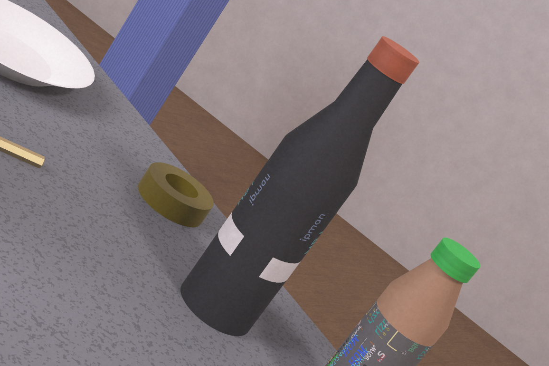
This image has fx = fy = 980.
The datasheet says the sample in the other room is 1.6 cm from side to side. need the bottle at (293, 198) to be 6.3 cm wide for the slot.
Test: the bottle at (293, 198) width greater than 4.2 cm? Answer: yes
